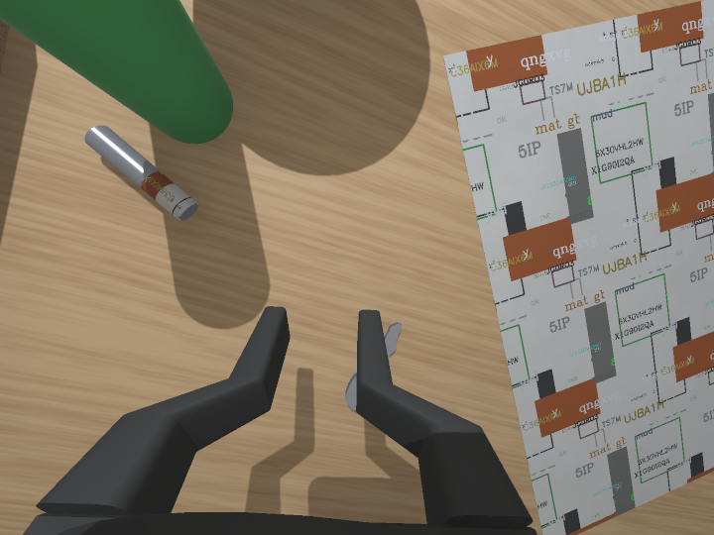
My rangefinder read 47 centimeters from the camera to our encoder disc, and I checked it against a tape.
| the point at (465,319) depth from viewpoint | 15 centimeters |
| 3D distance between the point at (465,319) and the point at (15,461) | 22 centimeters |
